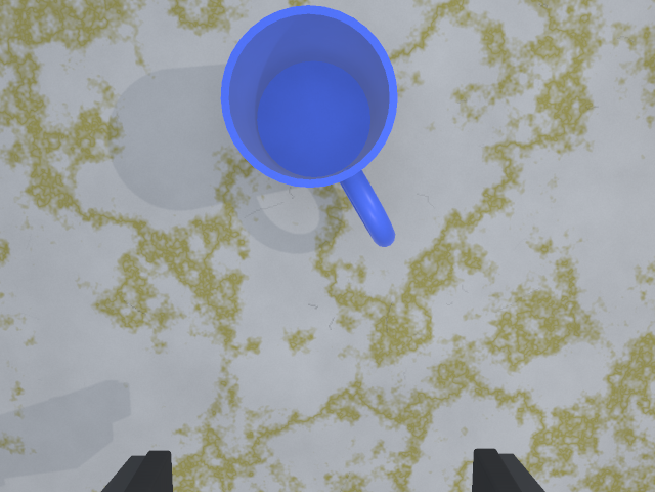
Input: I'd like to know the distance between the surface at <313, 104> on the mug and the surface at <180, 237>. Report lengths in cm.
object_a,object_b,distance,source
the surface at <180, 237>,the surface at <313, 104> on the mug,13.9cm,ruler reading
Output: 13.9 centimetres
